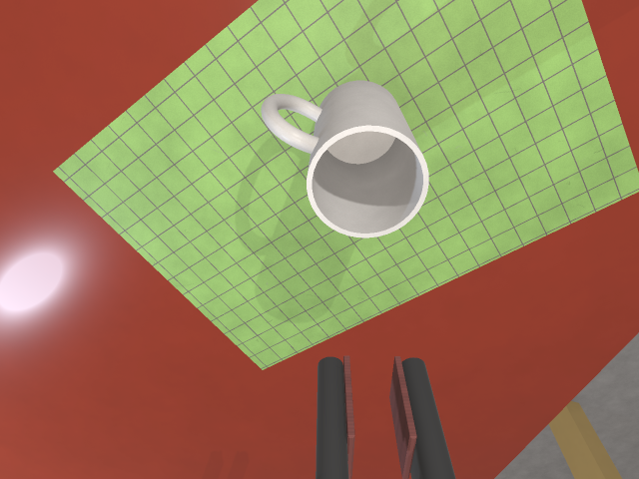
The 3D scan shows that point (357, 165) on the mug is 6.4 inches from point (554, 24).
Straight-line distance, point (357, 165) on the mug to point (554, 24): 6.4 inches.
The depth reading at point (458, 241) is 14.9 inches.
